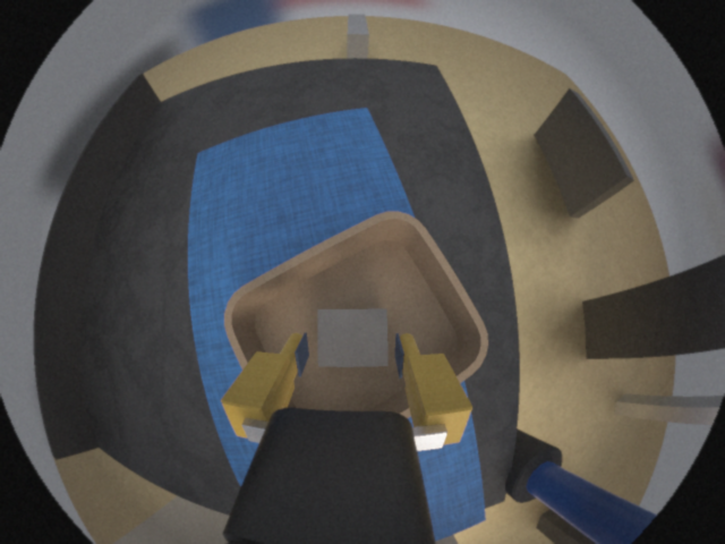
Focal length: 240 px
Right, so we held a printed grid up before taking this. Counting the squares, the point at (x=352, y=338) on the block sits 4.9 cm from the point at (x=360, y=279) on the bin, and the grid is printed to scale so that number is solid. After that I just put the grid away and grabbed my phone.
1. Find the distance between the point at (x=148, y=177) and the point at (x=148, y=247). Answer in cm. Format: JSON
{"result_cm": 11.5}
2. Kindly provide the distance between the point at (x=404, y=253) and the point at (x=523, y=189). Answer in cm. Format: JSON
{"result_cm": 122.1}
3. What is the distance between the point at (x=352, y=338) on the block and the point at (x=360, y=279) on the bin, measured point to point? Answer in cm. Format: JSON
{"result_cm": 4.9}
